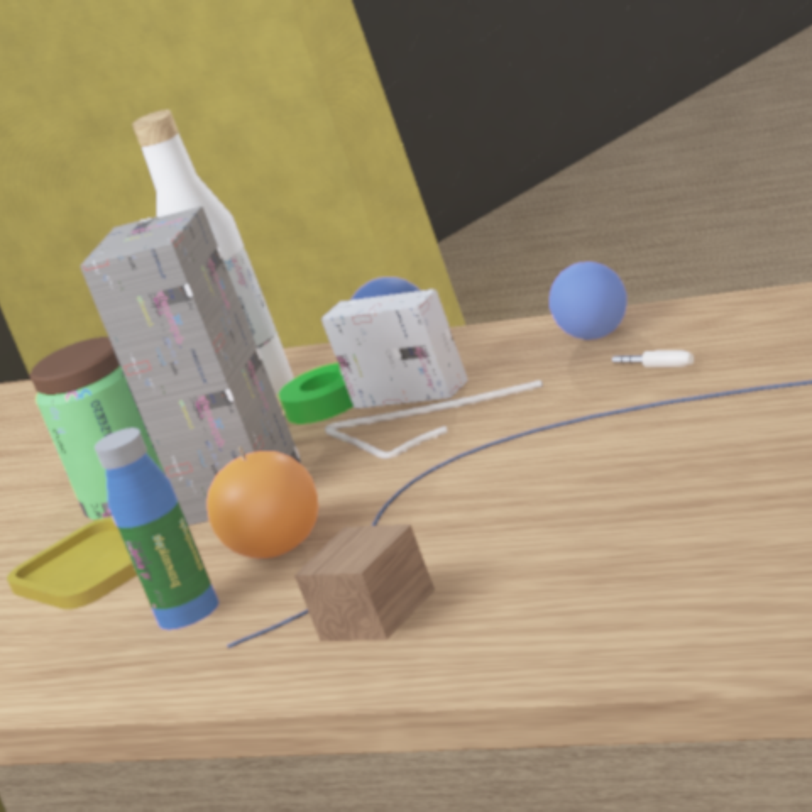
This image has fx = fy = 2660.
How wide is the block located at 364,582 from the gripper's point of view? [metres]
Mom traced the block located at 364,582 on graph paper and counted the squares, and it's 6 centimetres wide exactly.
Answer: 0.06 m.
